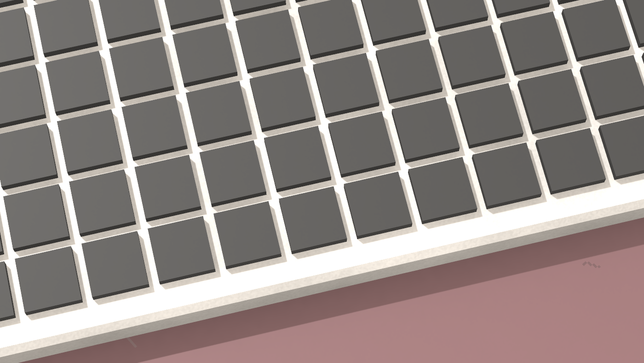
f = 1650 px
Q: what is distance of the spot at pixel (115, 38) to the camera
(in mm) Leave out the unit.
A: 486
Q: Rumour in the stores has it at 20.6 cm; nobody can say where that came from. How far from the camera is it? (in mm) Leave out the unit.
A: 486
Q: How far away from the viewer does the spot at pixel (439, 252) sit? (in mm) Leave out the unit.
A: 468
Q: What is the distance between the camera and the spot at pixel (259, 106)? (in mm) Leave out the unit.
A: 478
